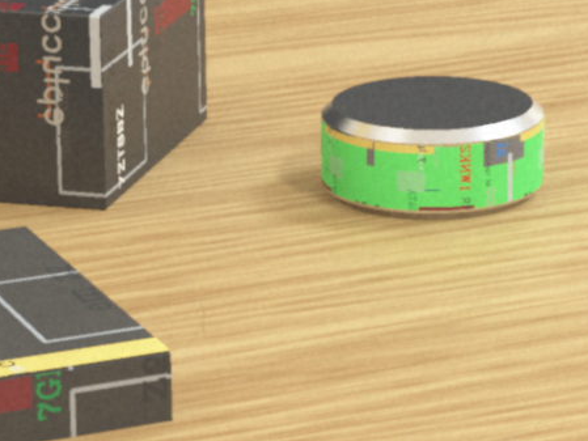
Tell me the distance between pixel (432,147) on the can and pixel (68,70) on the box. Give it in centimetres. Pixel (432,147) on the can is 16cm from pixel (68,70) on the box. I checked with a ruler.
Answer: 16
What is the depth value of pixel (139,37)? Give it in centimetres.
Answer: 152.2
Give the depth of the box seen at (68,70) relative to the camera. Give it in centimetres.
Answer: 148
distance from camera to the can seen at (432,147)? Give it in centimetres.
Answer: 146.2
